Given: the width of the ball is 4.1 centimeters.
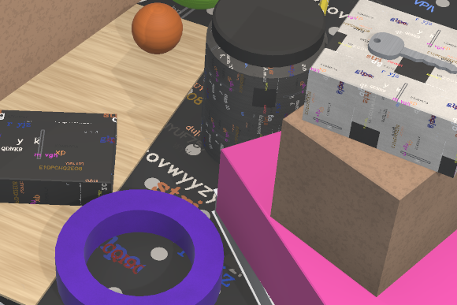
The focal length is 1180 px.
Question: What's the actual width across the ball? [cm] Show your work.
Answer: Real size = 4.1 cm (from the question)
There's nothing to calculate: the width is 4.1 cm.
